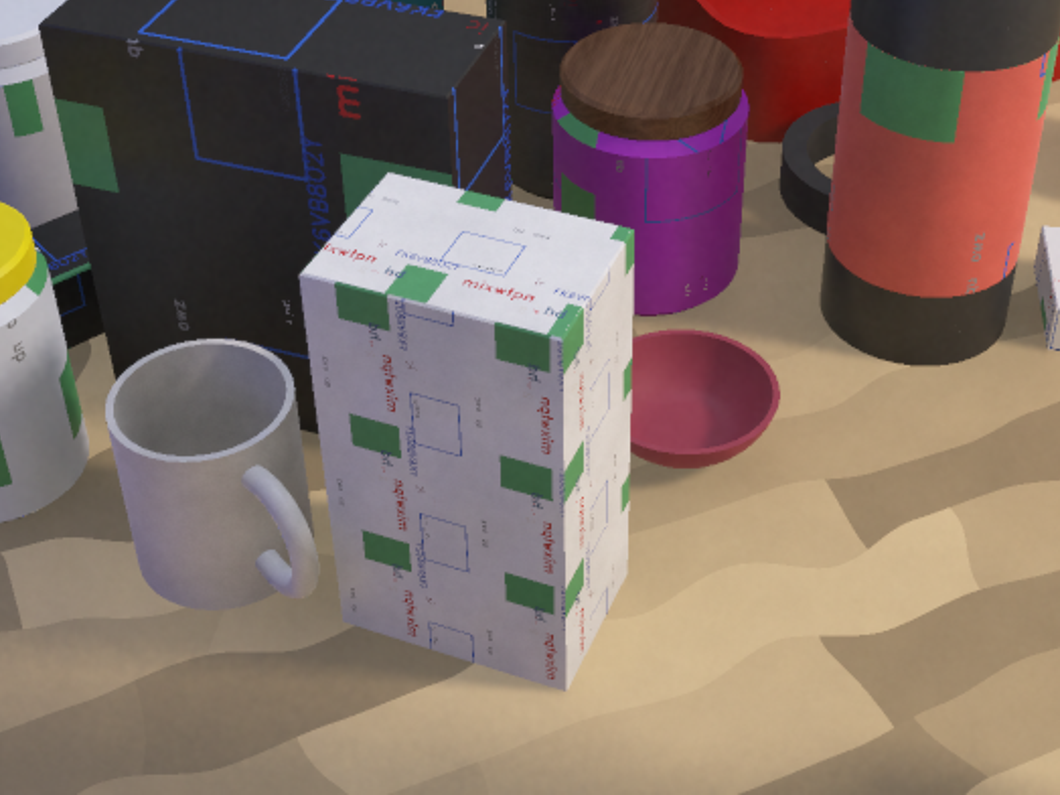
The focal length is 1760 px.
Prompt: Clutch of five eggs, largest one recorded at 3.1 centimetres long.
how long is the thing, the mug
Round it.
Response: 11 centimetres

